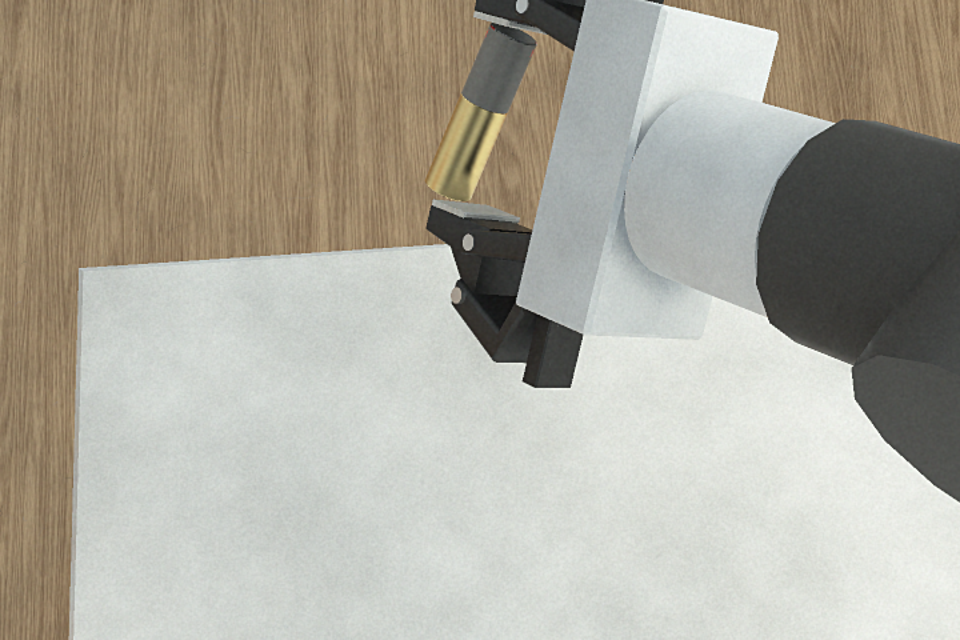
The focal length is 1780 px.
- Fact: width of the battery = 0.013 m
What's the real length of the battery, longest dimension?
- 0.049 m
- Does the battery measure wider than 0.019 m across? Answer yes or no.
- no
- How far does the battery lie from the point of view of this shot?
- 0.468 m
